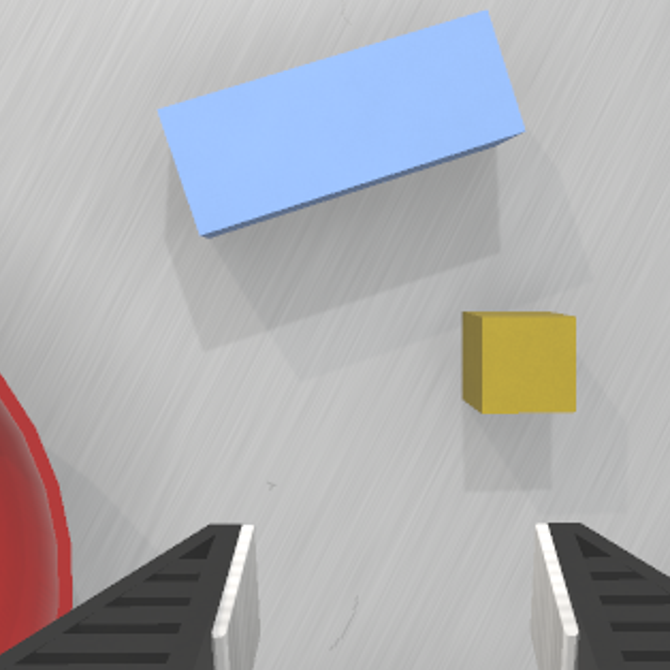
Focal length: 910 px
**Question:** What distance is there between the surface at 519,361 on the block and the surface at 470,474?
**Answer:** 4.2 cm.

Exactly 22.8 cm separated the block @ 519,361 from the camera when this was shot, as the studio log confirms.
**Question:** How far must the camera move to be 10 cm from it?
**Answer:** 12.8 cm.

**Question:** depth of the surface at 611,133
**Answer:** 24.9 cm.

